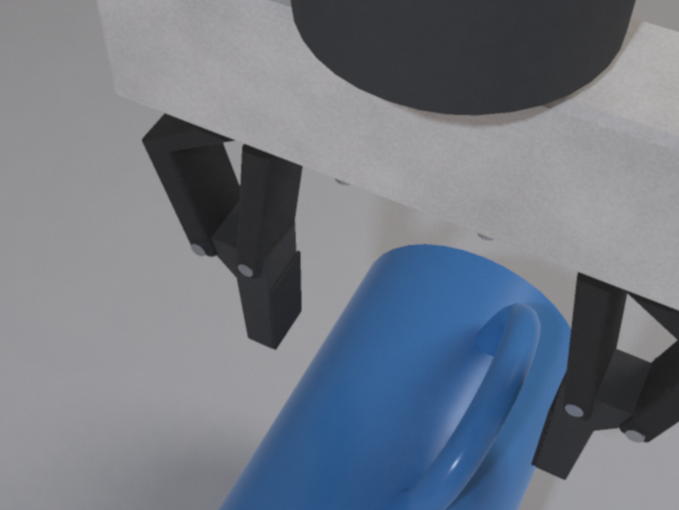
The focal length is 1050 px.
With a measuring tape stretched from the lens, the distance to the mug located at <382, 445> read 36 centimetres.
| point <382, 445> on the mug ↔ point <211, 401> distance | 22.4 centimetres |
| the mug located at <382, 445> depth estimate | 36 centimetres |
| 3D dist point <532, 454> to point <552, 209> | 17 centimetres |
